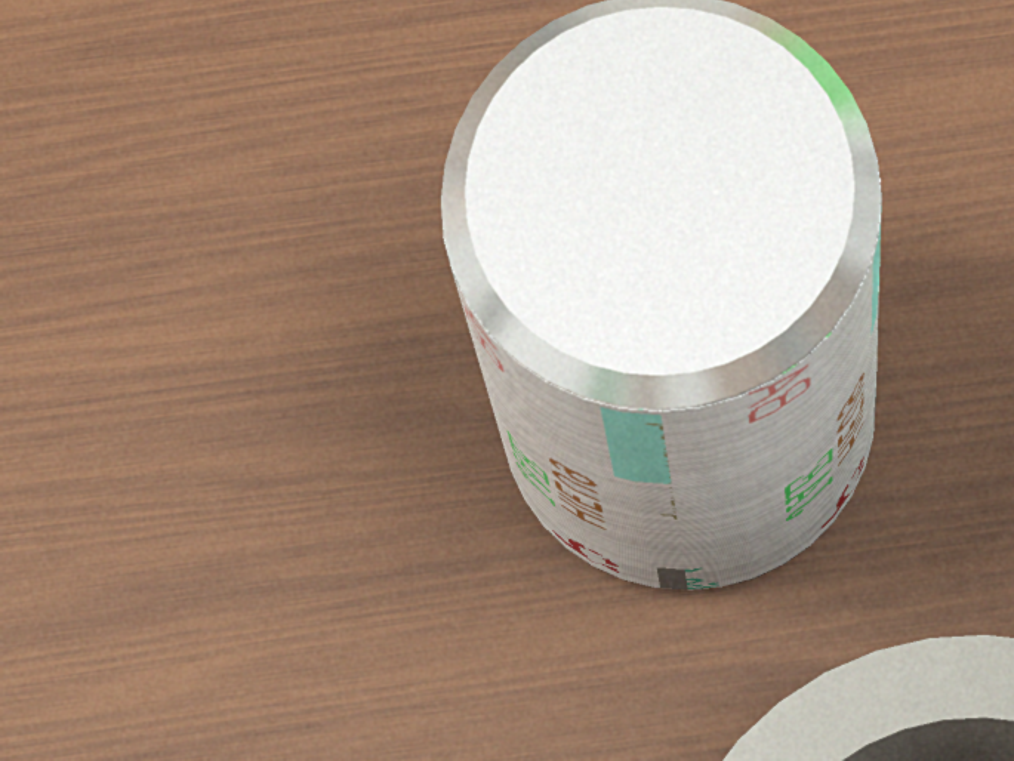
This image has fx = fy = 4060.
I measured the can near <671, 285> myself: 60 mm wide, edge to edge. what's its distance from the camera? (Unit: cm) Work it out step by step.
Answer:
Physical size = 6.0 cm (as stated)
Edge pixels: (475, 349), (880, 230)
Size in pixels = √((880 - 475)² + (349 - 230)²) = 422 px
Depth = focal length · physical size / size in pixels = 4060 · 6.0 / 422 = 57.7 cm
